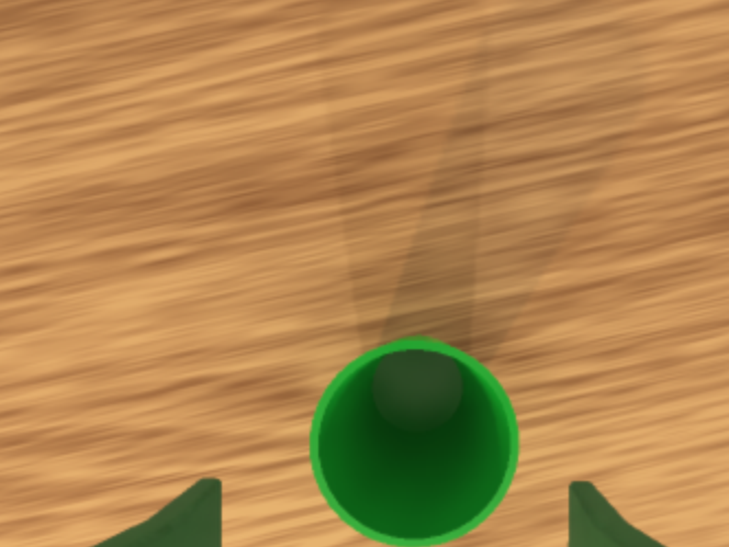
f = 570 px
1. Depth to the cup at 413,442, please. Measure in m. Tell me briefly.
The range from the camera to the cup at 413,442 is 0.263 m.
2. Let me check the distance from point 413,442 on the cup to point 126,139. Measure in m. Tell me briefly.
A string stretched from point 413,442 on the cup to point 126,139 would measure 0.197 m.
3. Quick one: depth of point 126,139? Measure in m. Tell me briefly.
The z-distance from the camera to point 126,139 is 0.288 m.
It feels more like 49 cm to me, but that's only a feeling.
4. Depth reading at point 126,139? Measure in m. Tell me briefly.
Point 126,139 has a depth from the camera of 0.288 m.
